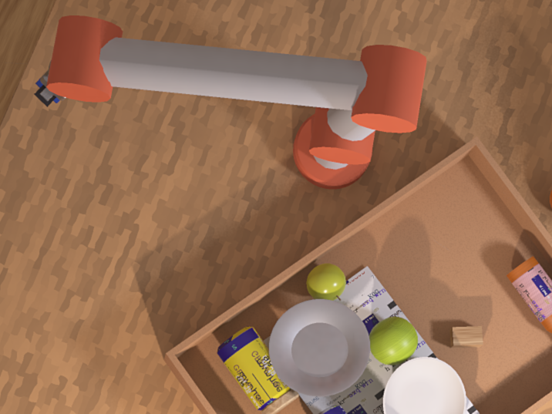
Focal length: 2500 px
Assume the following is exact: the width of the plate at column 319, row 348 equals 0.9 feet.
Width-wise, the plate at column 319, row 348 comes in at 0.9 feet.
